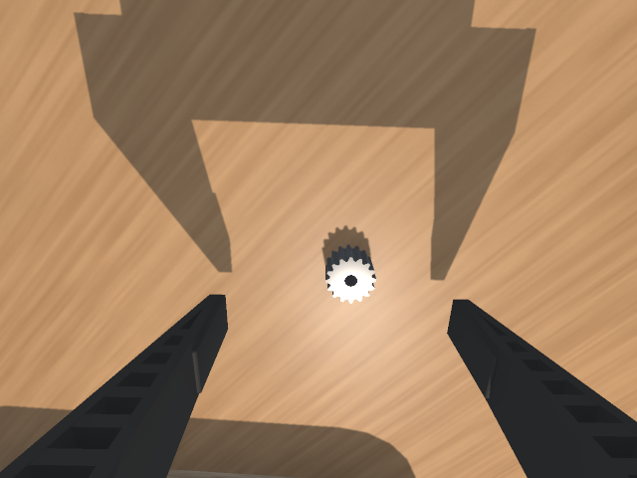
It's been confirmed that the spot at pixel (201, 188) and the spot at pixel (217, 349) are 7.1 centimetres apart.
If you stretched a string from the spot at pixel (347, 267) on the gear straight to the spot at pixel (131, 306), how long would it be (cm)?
11.6 cm
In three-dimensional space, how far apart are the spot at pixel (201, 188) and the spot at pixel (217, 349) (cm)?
7.1 cm
